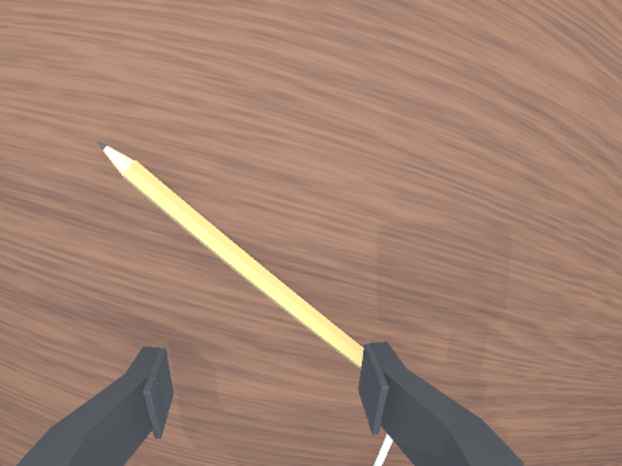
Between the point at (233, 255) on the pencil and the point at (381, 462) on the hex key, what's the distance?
It's about 12.8 cm.
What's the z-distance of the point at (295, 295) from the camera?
Depth: 13.7 cm.
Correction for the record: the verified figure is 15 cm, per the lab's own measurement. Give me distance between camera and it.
It's 15 cm away.
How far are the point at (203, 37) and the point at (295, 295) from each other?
10.2 cm
